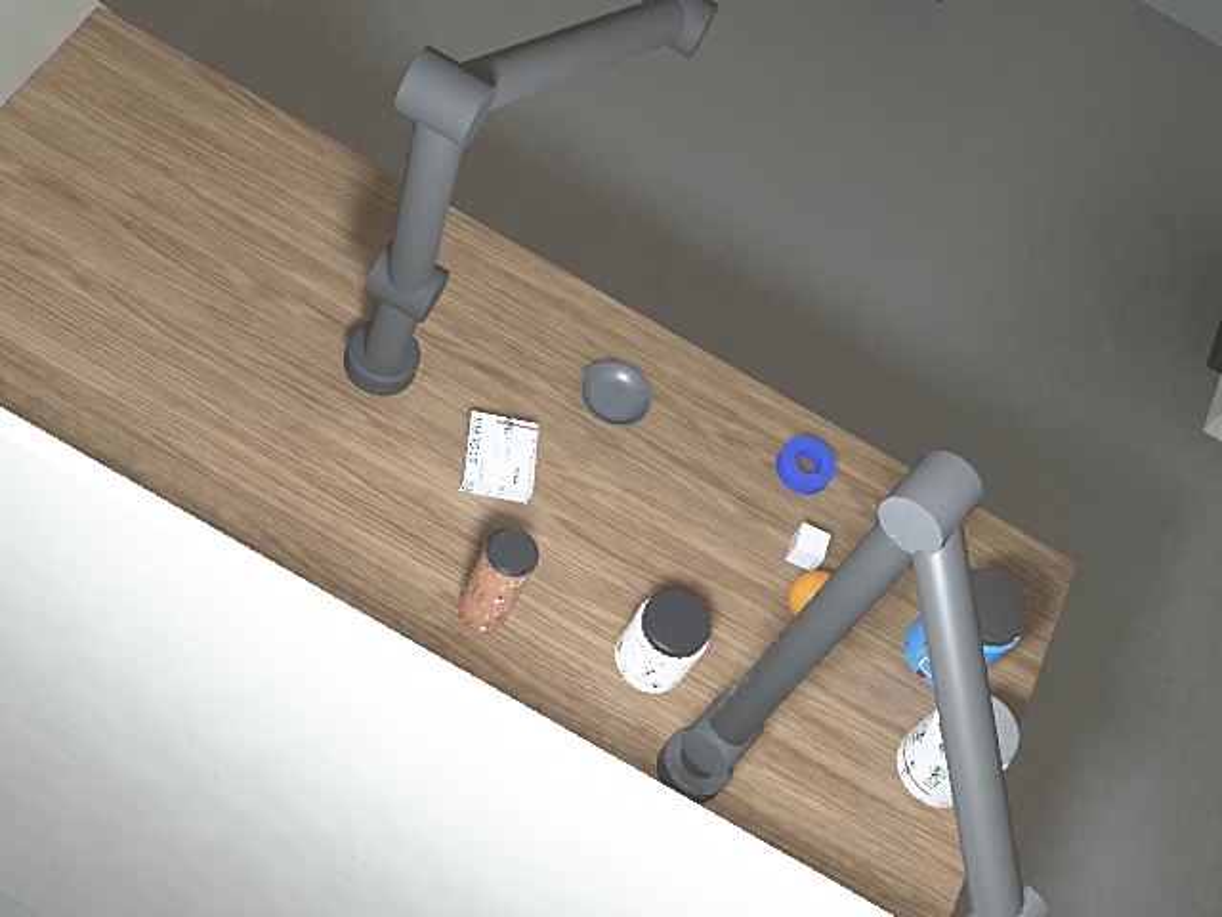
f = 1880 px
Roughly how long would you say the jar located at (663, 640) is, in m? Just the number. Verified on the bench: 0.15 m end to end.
0.15
